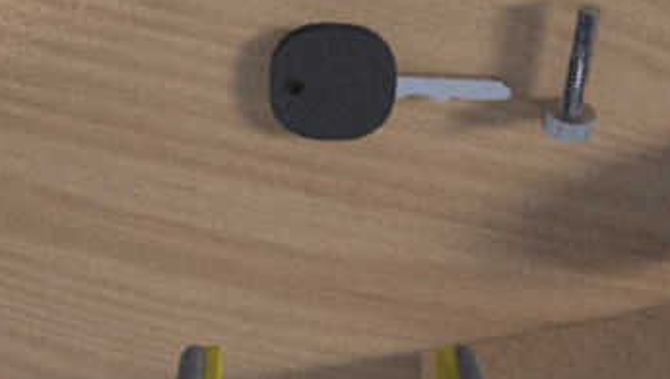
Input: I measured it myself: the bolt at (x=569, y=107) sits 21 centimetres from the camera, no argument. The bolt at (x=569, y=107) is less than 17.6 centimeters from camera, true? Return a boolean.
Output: False
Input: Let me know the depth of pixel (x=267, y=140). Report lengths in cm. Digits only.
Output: 22.8
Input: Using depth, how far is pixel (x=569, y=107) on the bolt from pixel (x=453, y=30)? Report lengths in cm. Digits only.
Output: 4.2
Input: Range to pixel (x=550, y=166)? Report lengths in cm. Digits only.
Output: 23.7
